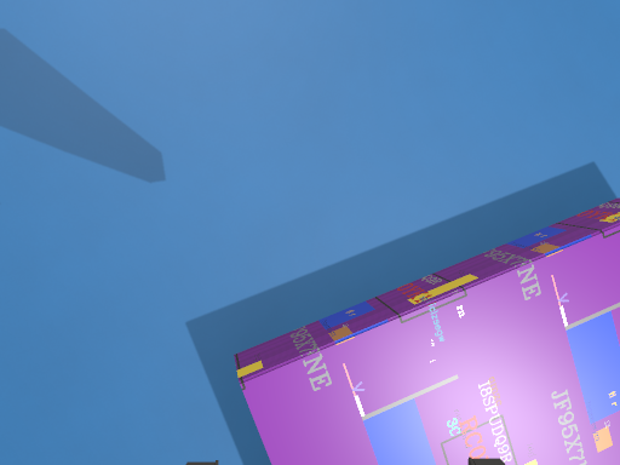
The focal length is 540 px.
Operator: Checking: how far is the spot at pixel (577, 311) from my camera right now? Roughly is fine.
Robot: around 0.25 metres
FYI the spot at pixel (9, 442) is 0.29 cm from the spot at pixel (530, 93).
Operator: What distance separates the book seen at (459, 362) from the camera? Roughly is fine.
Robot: around 0.24 metres
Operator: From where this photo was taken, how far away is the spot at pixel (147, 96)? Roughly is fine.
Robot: around 0.23 metres
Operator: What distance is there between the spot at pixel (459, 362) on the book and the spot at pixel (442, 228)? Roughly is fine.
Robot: around 0.07 metres
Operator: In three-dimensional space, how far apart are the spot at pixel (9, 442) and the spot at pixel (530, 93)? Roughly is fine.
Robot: That 0.29 cm doesn't fit this picture. I'd estimate 0.29 metres.
